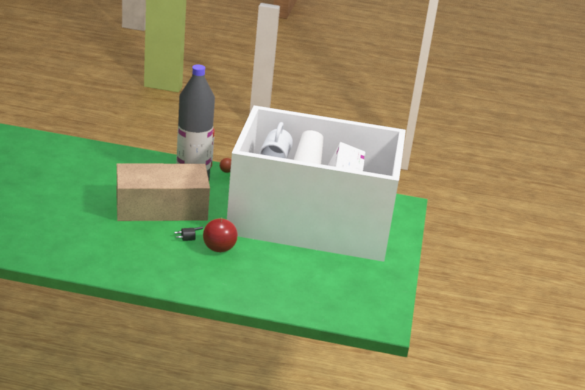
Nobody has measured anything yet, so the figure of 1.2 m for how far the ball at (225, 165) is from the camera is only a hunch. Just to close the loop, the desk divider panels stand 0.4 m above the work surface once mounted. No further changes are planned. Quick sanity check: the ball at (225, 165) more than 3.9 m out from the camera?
No
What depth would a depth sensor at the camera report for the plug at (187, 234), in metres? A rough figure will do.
2.3 m
